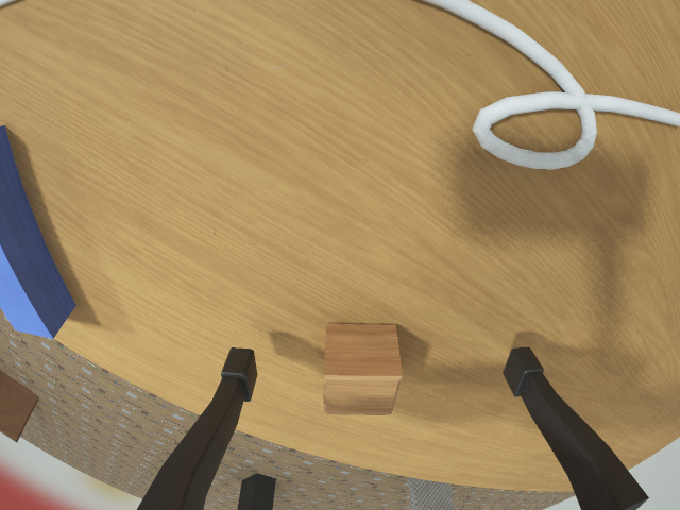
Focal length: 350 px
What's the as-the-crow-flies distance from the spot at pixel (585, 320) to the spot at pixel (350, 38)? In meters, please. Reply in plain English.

Estimated: 0.161 metres.

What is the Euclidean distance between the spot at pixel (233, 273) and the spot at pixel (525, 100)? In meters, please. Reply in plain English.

Looks like 0.115 metres.

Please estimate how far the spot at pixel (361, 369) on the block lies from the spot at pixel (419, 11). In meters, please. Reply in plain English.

approx 0.116 metres

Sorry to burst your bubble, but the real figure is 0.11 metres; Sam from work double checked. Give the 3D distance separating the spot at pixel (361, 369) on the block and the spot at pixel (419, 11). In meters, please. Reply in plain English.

Straight line: 0.11 metres.

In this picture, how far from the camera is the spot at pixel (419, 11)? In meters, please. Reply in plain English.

The camera is 0.073 metres from the spot at pixel (419, 11).

